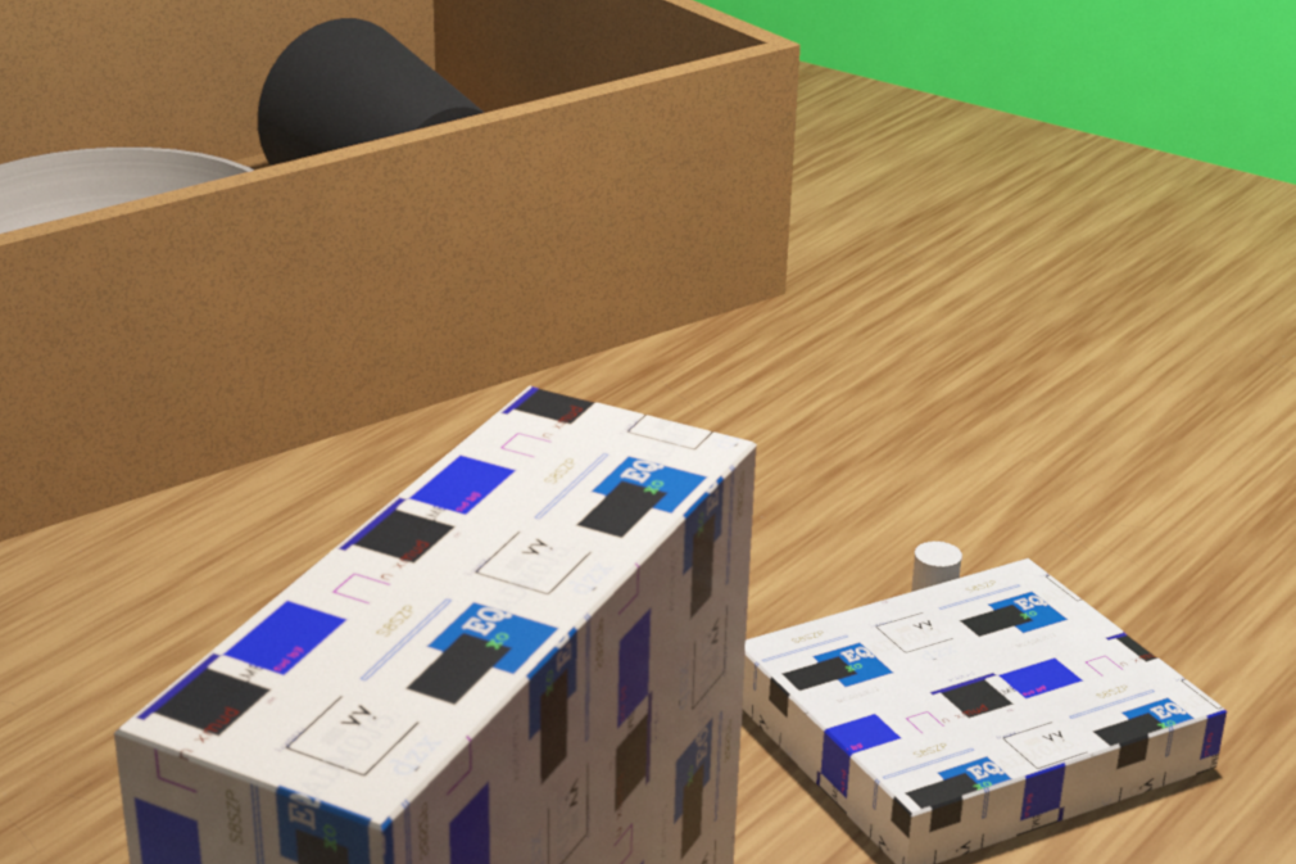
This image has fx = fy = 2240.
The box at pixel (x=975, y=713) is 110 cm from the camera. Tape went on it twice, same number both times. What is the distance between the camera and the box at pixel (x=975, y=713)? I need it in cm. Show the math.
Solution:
Depth: about 110.0 cm (your figure)
So the depth is 110.0 cm.
